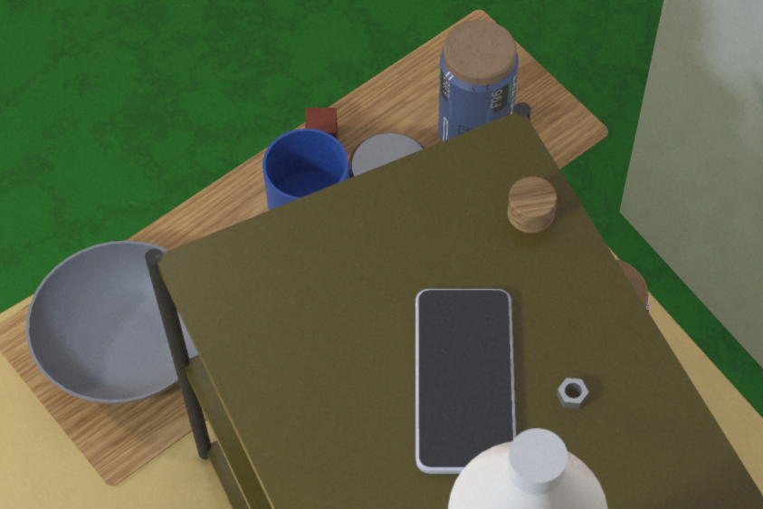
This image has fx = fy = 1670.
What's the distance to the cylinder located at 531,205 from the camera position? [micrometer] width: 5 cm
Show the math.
Actual size ≈ 5.0 cm (from the question)
Opposite edges: (508, 204), (555, 204)
Size in pixels = 555 − 508 = 47 px
Distance from the camera = focal length × actual size ÷ size in pixels = 1670 × 5.0 ÷ 47 = 177.7 cm
